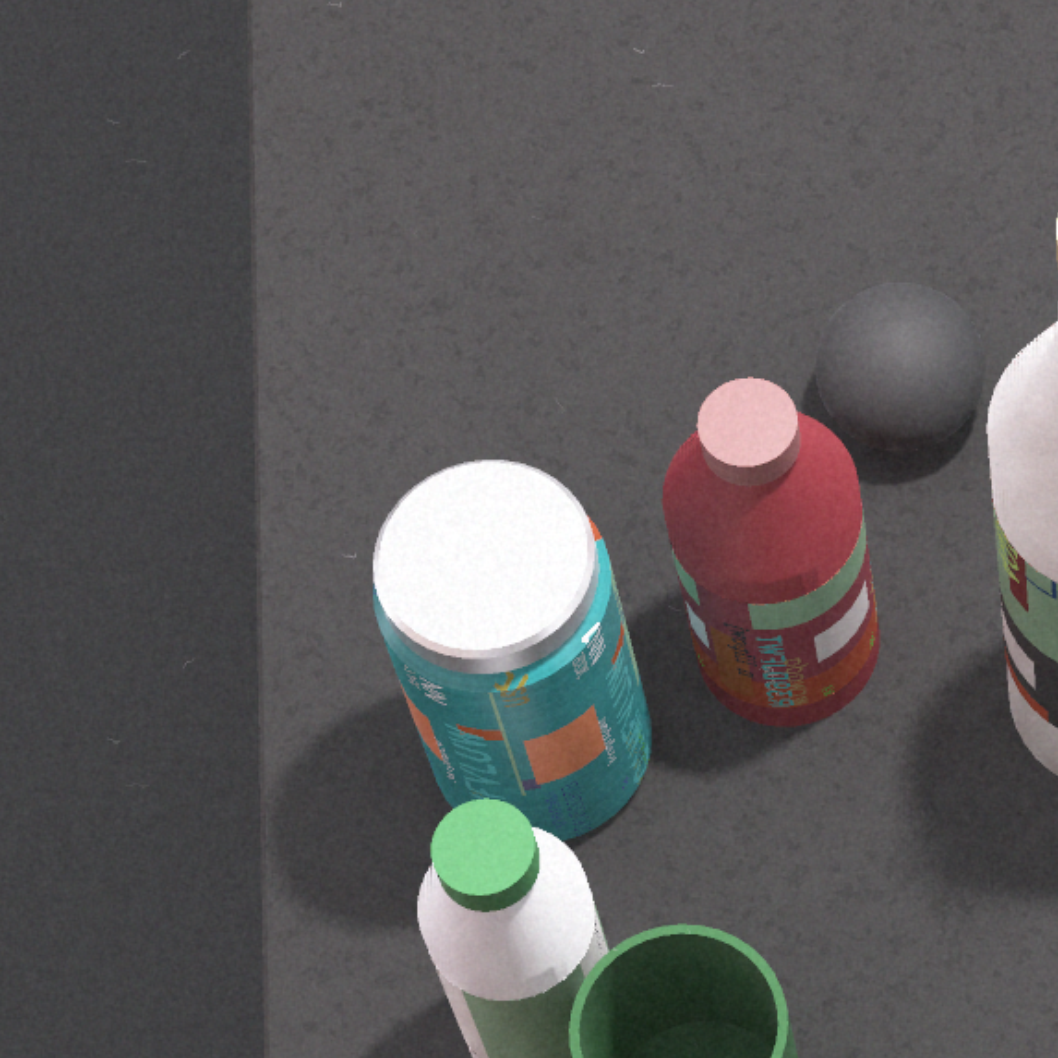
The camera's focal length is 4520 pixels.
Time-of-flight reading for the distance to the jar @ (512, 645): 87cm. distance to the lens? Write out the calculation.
Depth ≈ 87.0 cm (your figure)
No estimate is needed, so the answer is 87.0 cm.
